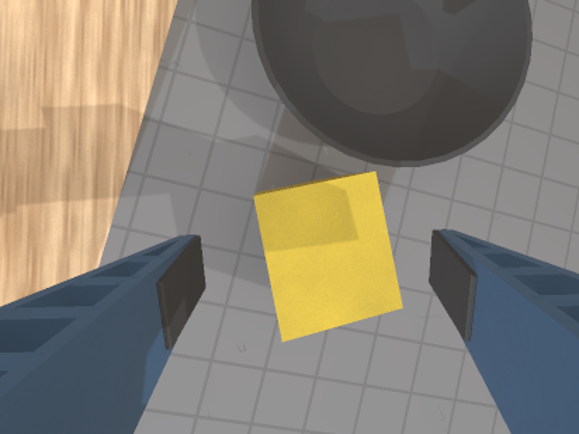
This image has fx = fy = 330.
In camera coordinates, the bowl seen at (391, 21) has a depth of 17.3 cm.
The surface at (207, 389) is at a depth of 19.3 cm.
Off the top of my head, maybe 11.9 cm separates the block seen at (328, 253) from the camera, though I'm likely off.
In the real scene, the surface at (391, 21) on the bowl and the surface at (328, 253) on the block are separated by 14.3 cm, point to point.
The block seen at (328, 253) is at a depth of 12.7 cm.
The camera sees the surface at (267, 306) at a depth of 19 cm.
